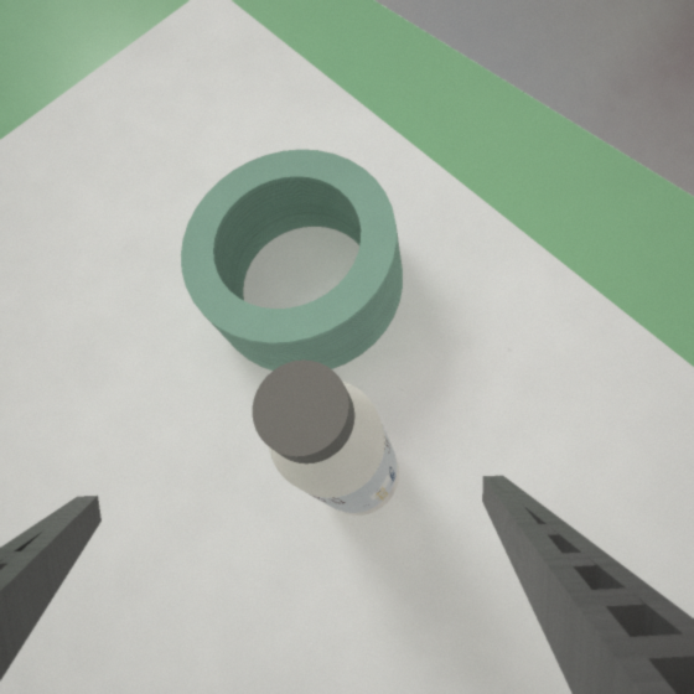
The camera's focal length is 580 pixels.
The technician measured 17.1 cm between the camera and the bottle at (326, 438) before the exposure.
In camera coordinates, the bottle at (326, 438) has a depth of 17.1 cm.
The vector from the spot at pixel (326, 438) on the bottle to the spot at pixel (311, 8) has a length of 36.3 cm.
